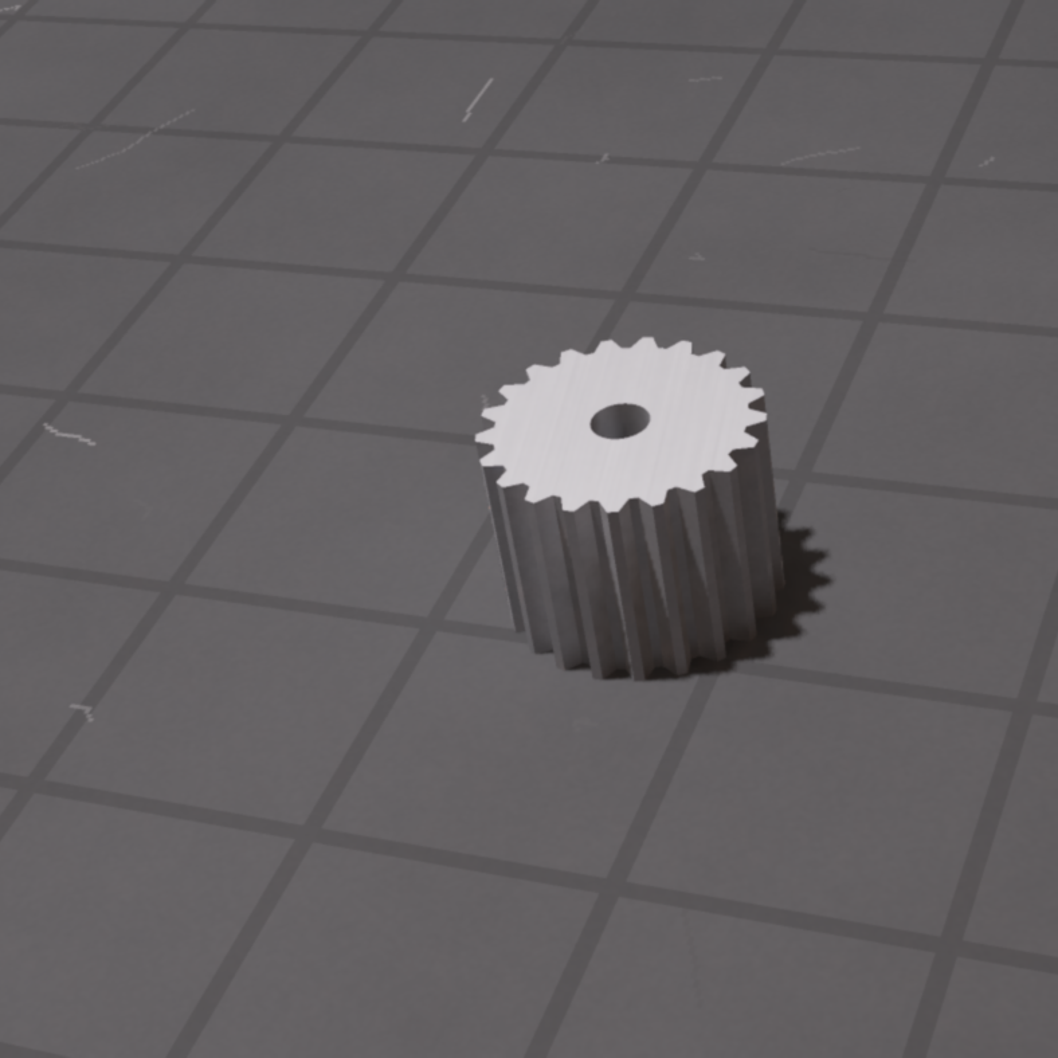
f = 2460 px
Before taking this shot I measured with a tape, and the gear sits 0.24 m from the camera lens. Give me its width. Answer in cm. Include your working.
Distance from the camera = 24.0 cm (given)
Endpoints: (494, 530), (773, 487)
Size in the image = √((773 - 494)² + (530 - 487)²) = 282 px
Real size = distance from the camera × size in the image / focal length = 24.0 × 282 / 2460 = 2.8 cm
